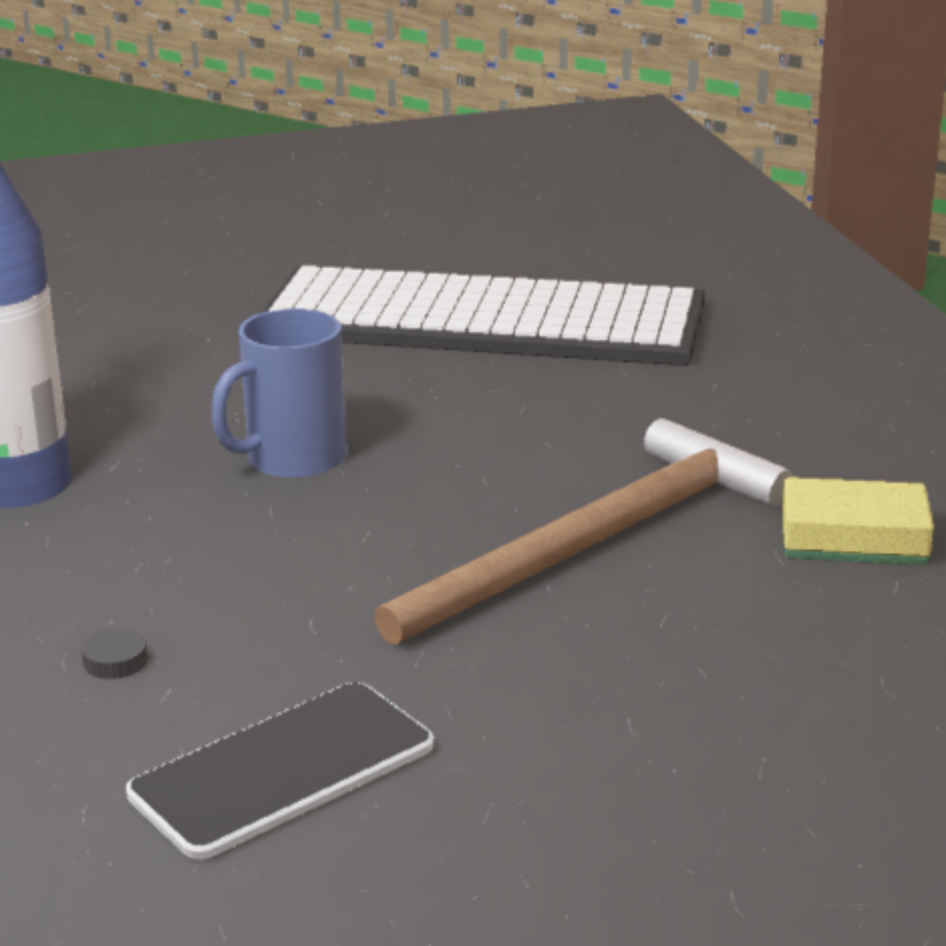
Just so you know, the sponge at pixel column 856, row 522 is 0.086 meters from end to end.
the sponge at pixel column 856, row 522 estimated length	0.086 meters
